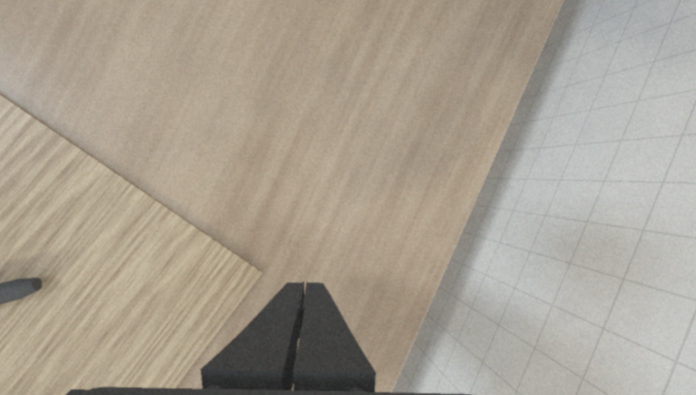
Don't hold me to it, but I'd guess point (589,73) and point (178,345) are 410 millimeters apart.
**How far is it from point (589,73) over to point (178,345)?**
323 millimeters

